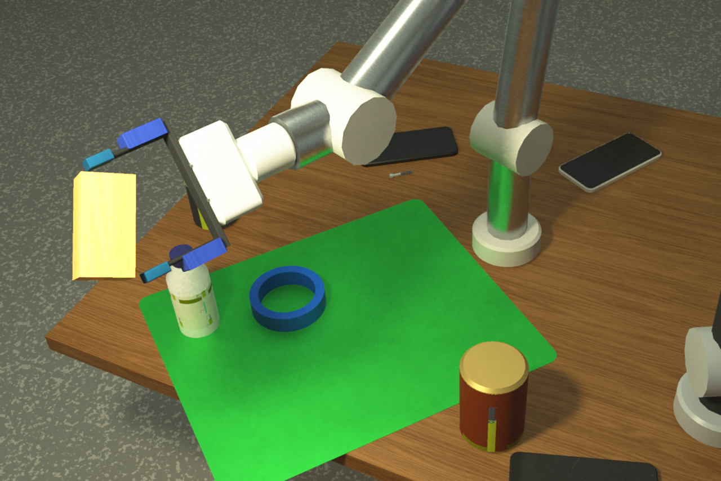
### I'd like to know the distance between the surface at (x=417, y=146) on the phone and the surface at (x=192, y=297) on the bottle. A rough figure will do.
~19 inches.

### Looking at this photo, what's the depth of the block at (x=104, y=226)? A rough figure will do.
~31 inches.

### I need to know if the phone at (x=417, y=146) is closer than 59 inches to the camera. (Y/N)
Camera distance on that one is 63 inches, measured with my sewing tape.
N.

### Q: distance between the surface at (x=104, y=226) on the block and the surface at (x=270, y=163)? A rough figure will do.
~7 inches.

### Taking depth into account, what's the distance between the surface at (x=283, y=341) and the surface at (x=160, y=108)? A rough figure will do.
~73 inches.

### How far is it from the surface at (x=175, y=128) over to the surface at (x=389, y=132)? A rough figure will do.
~79 inches.

